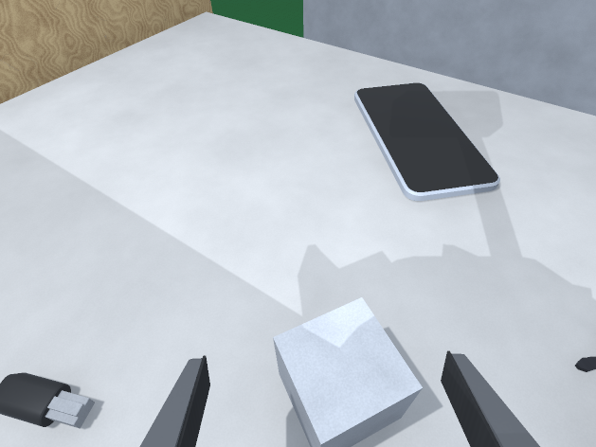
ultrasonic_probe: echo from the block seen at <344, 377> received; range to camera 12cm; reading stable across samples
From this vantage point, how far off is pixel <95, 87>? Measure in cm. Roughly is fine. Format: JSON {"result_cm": 32}
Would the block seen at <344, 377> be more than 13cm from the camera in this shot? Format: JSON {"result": false}
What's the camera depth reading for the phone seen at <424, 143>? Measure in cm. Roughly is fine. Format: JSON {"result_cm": 25}
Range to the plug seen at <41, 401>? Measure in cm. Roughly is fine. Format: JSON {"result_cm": 14}
